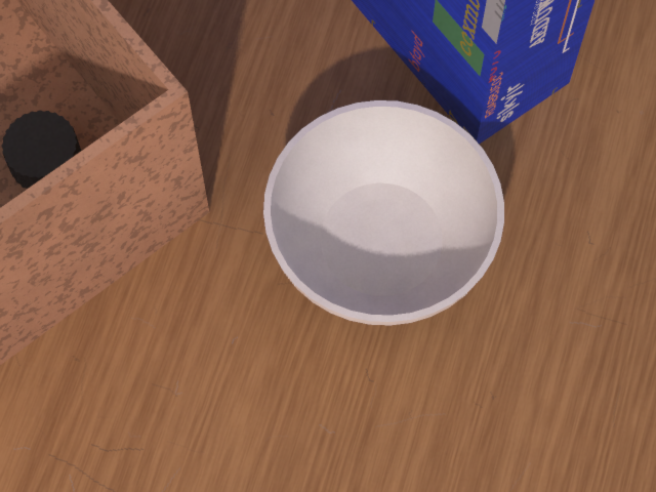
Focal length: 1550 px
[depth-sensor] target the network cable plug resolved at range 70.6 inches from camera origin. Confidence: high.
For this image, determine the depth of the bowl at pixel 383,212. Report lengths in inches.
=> 27.9 inches
